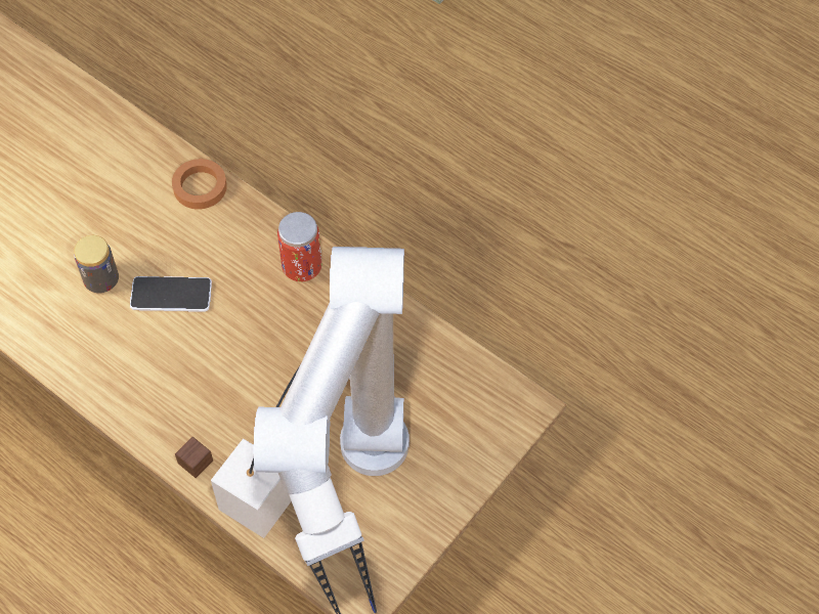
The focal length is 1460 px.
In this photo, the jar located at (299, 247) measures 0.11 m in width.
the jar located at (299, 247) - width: 0.11 m
